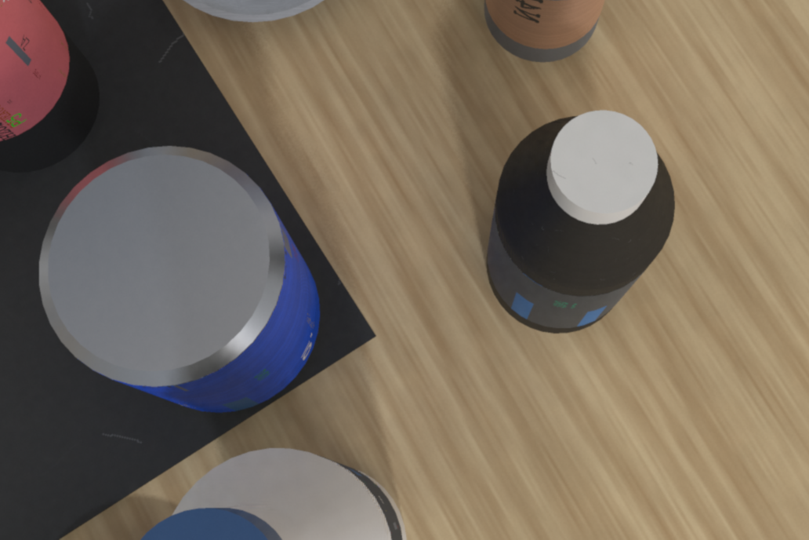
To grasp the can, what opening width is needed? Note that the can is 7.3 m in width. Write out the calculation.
7.3 m can't be right, so I'll go by the picture.
Distance ~ 35.1 cm
Endpoints: (142, 390), (227, 161)
Apparent span = sqrt((227 - 142)**2 + (390 - 161)**2) = 244 px
Focal length ~ 1170 px
Physical span = distance * apparent span / focal length = 35.1 * 244 / 1170 = 7.3 cm
